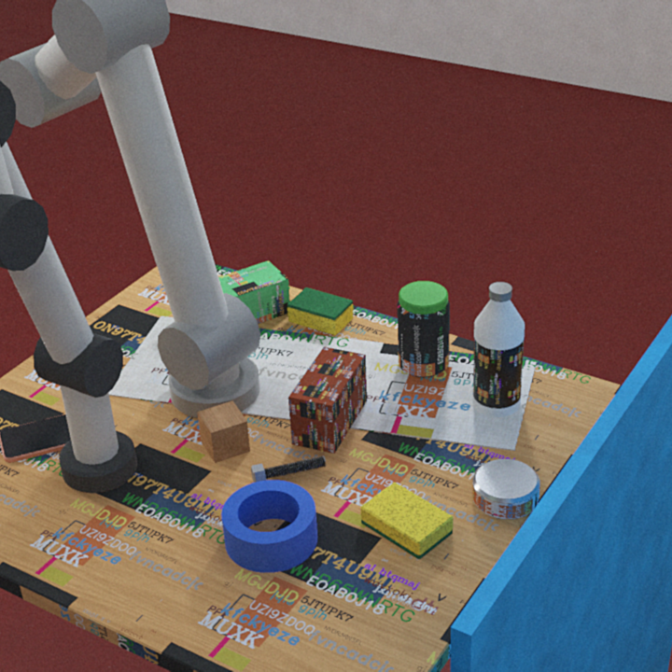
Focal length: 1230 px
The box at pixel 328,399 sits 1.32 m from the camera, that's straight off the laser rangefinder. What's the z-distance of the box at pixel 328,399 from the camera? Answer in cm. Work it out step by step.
Distance = 132.0 cm, as given
So the depth is 132.0 cm.
